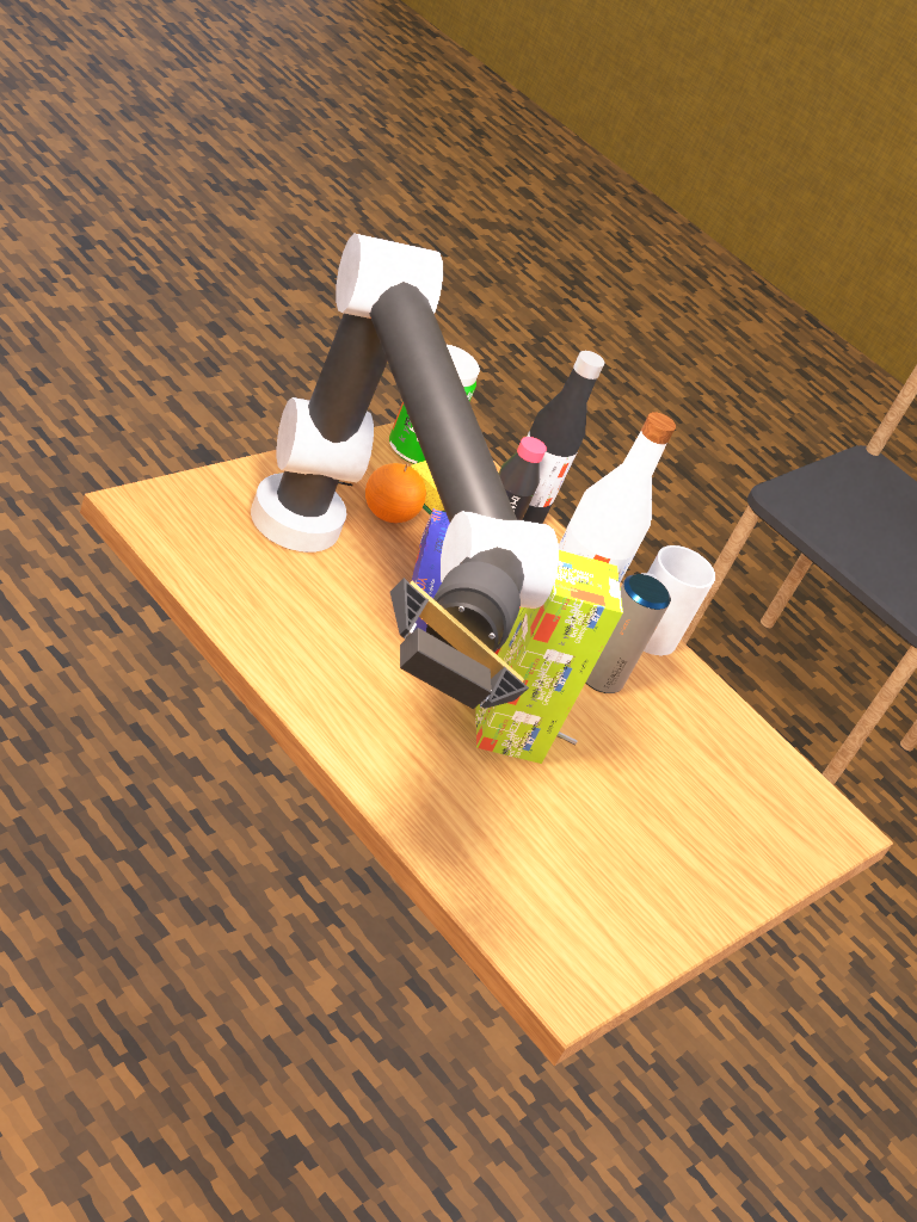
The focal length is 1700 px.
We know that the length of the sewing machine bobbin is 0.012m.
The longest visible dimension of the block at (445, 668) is 0.08m.
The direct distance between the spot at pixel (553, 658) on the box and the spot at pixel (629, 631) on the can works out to 0.18m.
